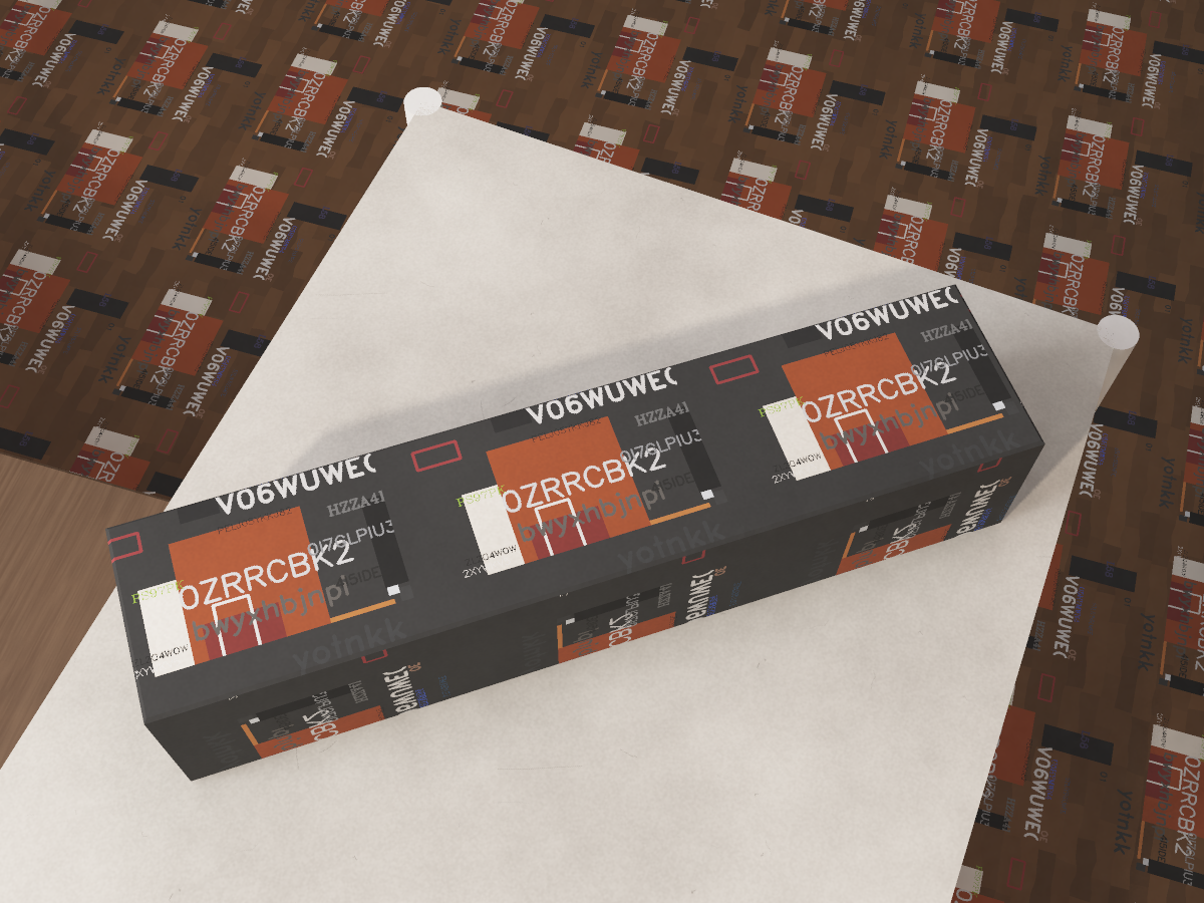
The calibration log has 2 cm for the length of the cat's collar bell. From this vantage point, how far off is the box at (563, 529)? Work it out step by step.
Physical span ≈ 19.5 cm
Endpoints: (131, 659), (1021, 402)
Span in the image = √((1021 − 131)² + (659 − 402)²) = 926 px
Focal length ≈ 1460 px
Distance = focal length × physical span / span in the image = 1460 × 19.5 / 926 = 30.7 cm
